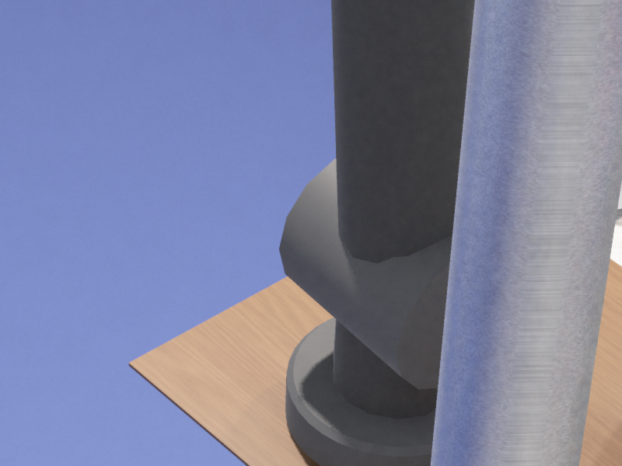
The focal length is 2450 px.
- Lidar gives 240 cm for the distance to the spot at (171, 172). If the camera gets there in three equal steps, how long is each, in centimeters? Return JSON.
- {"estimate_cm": 80}
